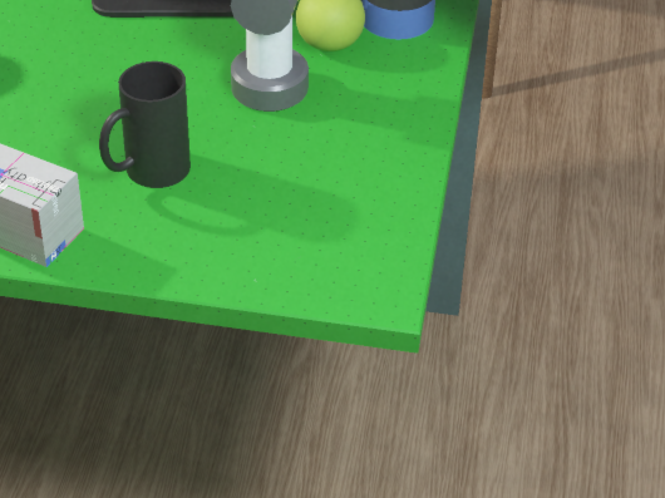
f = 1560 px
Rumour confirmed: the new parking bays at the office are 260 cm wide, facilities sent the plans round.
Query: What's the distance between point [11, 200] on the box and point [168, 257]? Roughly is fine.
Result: About 17 cm.
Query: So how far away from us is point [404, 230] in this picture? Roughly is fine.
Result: About 159 cm.
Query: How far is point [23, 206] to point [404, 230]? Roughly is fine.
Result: About 39 cm.
